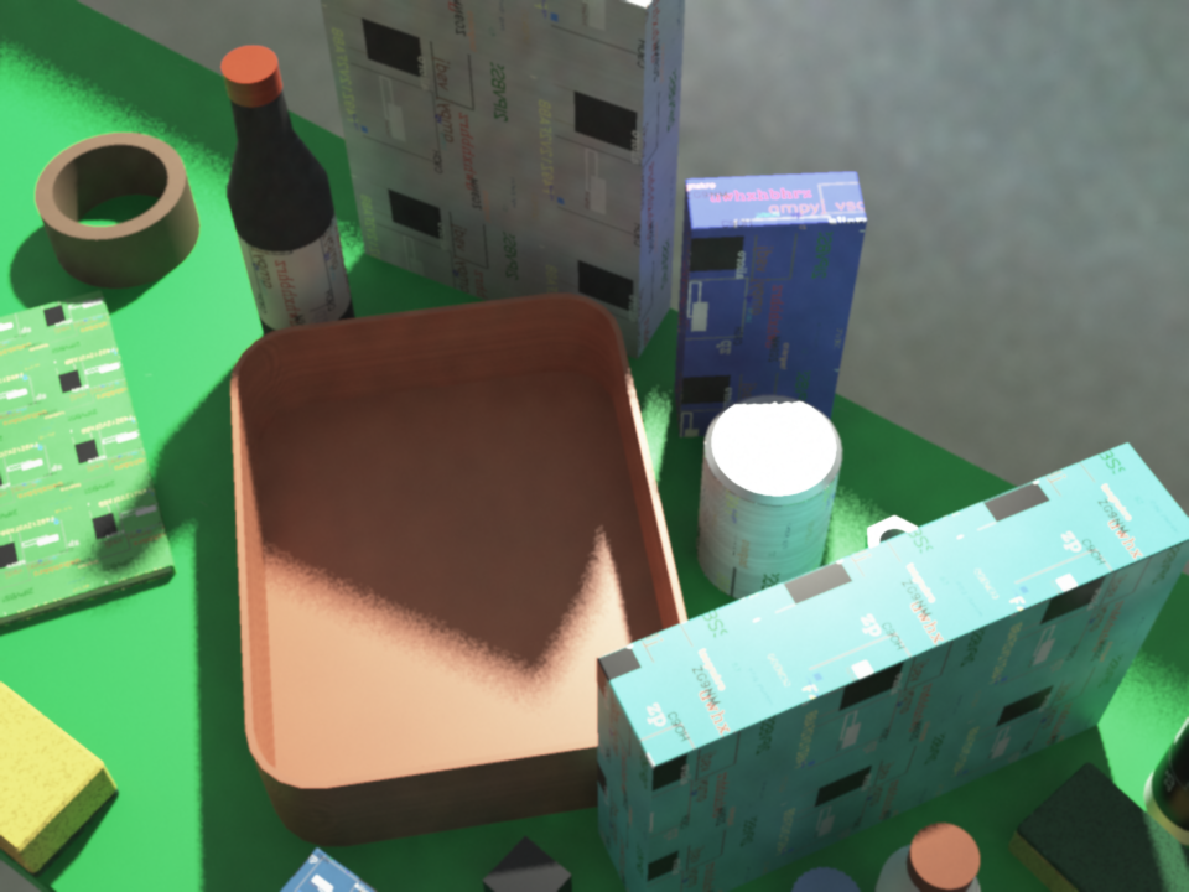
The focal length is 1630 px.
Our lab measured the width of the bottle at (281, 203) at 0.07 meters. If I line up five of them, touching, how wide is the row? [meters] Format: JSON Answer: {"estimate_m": 0.35}
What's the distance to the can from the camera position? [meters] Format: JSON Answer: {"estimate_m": 1.04}
